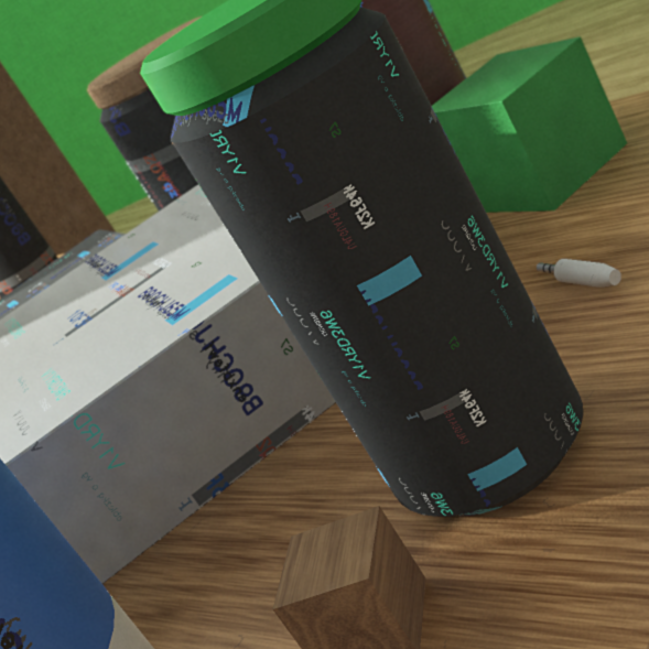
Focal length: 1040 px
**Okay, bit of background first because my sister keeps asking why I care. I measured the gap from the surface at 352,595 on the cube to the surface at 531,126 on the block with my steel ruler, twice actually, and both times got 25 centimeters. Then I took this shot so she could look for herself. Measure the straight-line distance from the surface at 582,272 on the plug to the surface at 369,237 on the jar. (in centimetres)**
14.4

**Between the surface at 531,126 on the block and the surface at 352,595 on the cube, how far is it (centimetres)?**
25

